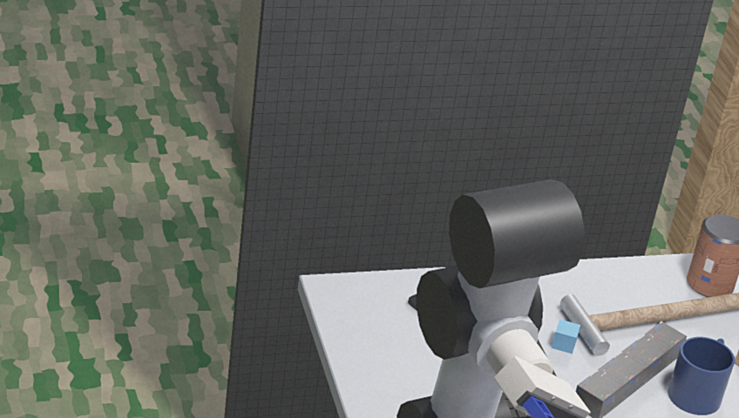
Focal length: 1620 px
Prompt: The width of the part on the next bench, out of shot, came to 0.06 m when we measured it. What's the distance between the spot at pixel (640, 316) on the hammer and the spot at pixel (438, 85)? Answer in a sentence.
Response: In the real scene, the spot at pixel (640, 316) on the hammer and the spot at pixel (438, 85) are separated by 0.55 m, point to point.

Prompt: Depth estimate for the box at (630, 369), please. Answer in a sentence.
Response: Relative to the camera, the box at (630, 369) sits at a depth of 2.25 m.

